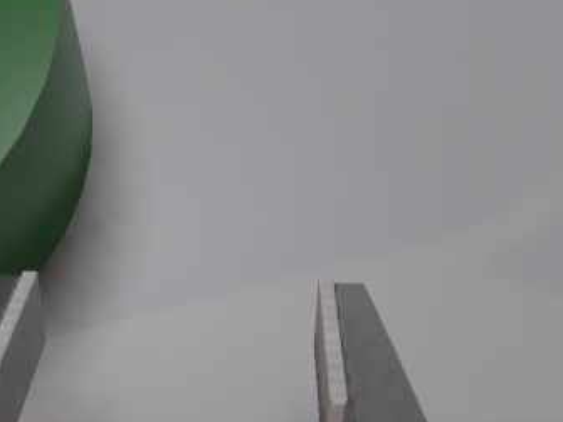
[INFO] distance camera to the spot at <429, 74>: 18.4 cm
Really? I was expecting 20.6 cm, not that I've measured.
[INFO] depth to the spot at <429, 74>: 18.4 cm
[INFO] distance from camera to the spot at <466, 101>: 18.3 cm
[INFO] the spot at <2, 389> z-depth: 10 cm
